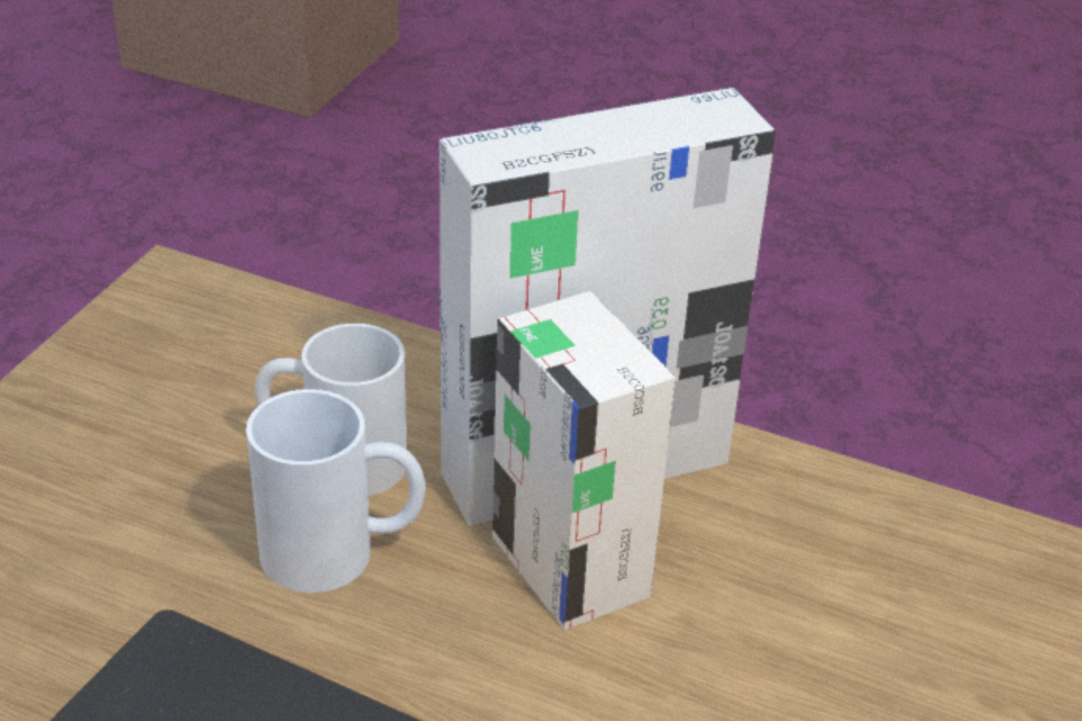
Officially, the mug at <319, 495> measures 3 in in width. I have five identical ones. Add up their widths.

15 in.

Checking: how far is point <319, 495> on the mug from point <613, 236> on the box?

6.7 in.

